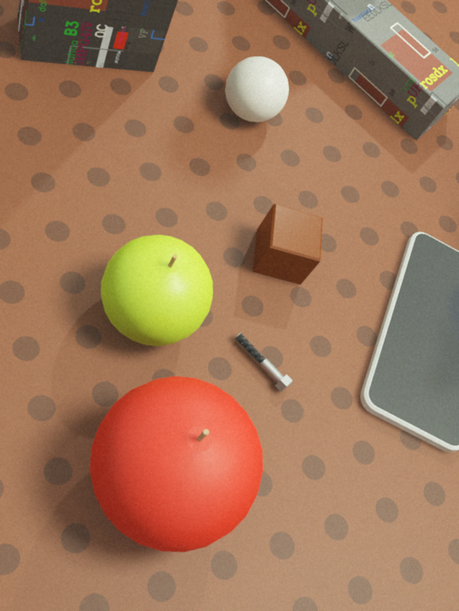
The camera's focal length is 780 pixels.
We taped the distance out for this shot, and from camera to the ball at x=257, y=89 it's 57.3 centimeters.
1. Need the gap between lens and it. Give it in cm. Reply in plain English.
It's 57.3 centimeters.
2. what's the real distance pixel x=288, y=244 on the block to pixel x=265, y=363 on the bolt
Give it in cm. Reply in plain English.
I get 8.1 centimeters.
